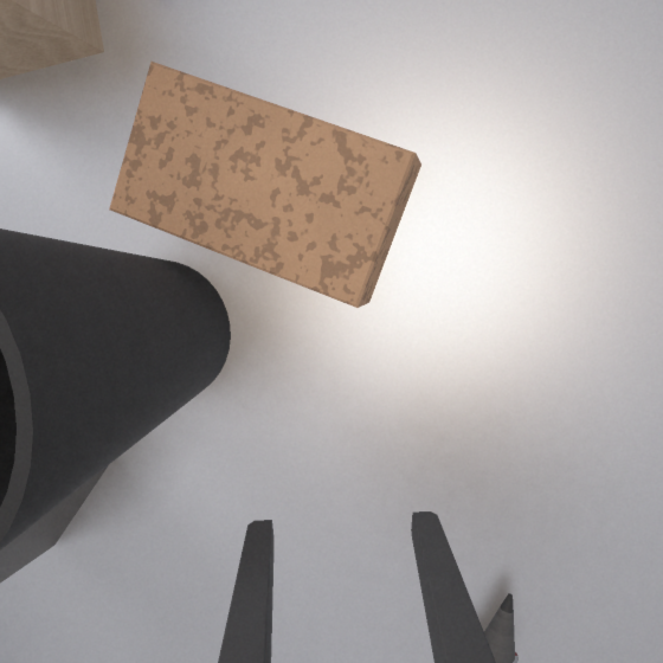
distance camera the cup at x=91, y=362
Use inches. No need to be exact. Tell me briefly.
Estimated at 5 inches.
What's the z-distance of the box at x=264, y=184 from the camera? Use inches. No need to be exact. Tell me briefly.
7 inches or so.
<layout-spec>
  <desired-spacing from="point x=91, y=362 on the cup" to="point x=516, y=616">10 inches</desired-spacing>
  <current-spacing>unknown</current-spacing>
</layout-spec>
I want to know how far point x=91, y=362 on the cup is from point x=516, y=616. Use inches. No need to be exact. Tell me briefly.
Straight line: 6 inches.
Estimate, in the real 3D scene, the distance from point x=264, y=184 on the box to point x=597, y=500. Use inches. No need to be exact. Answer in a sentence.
My estimate is 5 inches.
